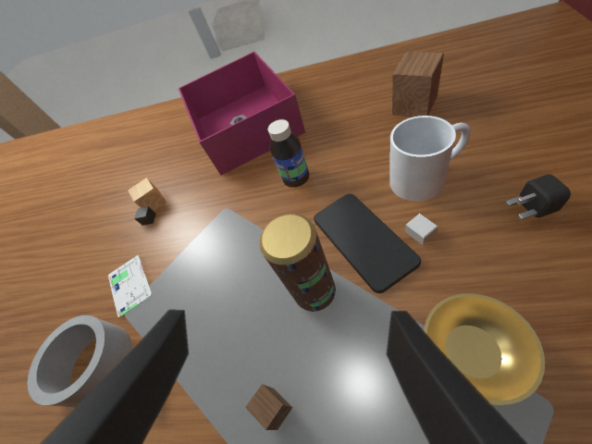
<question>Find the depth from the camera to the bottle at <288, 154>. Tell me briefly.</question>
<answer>424 mm, roughly.</answer>
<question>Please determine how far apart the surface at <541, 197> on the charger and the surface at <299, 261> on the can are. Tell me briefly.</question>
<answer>That's roughly 292 mm.</answer>
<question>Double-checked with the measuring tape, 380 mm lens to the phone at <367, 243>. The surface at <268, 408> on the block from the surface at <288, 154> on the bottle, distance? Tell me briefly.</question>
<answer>It comes to 306 mm.</answer>
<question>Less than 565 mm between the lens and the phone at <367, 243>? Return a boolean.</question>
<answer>True</answer>
